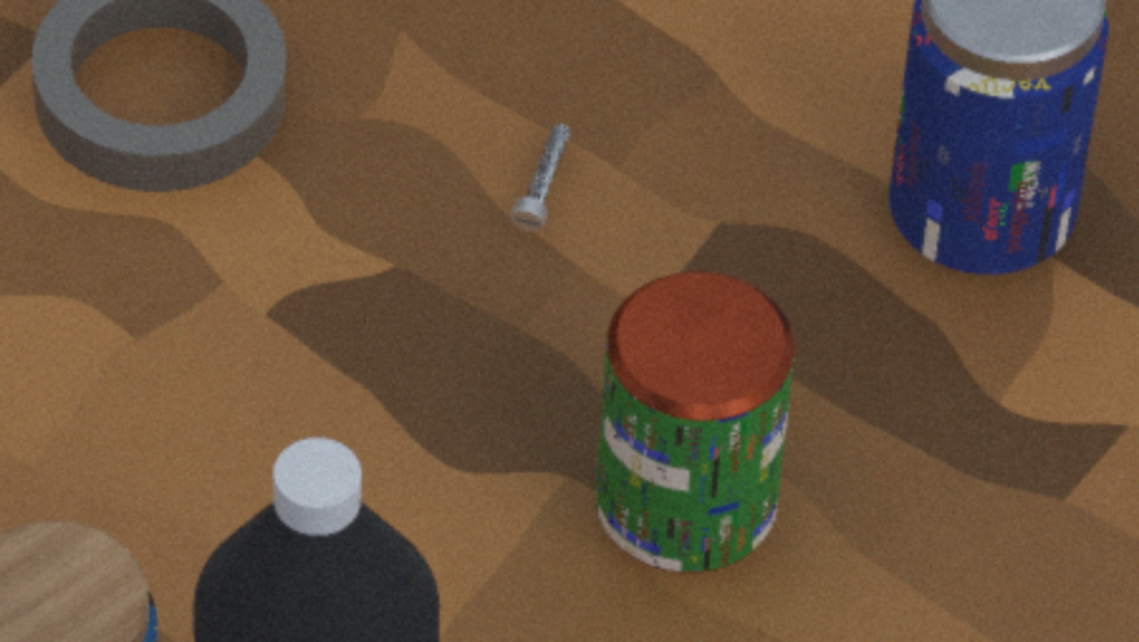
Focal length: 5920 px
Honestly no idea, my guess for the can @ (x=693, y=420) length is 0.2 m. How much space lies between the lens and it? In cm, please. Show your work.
Real size ≈ 12.4 cm
Endpoints: (675, 569), (708, 272)
Size in the image = √((708 − 675)² + (569 − 272)²) = 299 px
Depth = focal length × real size ÷ size in the image = 5920 × 12.4 ÷ 299 = 245.5 cm
